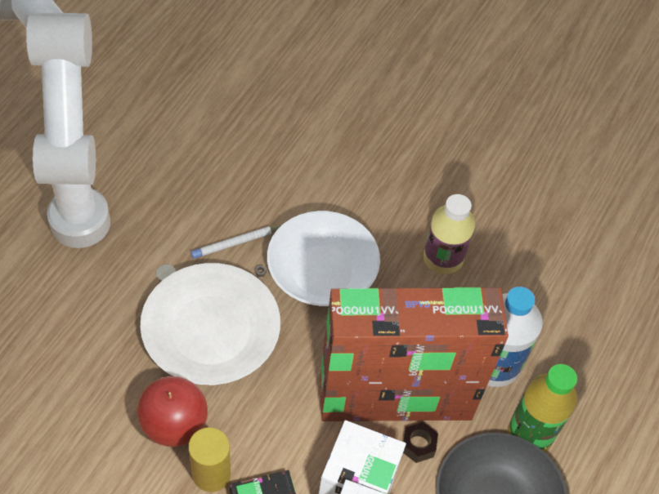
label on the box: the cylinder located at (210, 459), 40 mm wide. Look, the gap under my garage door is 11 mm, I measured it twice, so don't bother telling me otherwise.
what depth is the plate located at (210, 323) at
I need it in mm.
1221 mm
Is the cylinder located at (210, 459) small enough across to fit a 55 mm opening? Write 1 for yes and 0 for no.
1
